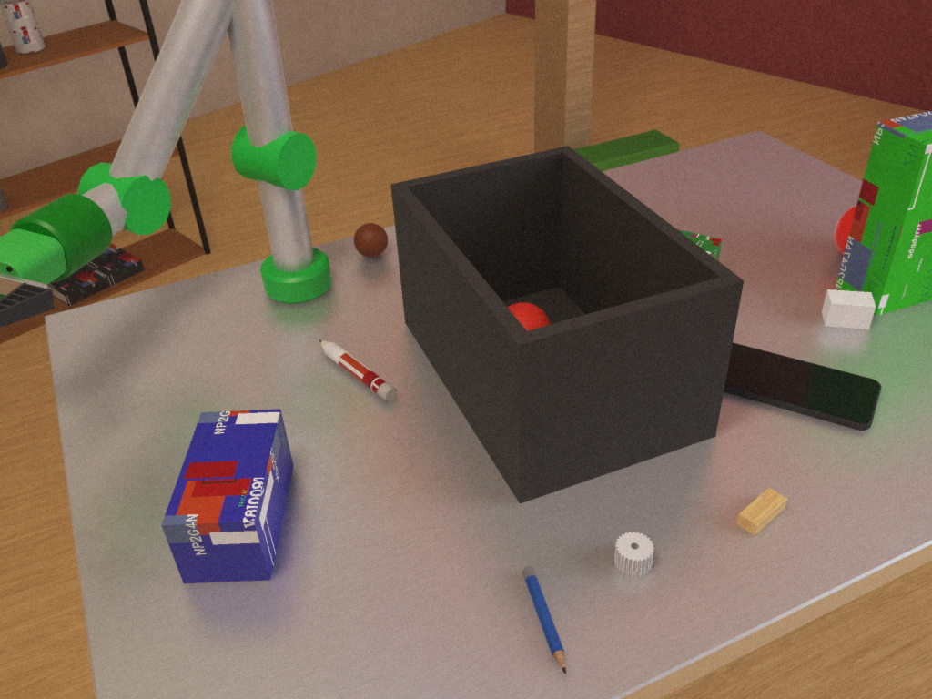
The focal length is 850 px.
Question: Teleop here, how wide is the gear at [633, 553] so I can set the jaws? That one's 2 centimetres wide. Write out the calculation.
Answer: True size = 2.0 cm (from the question)
So the width is 2.0 cm.
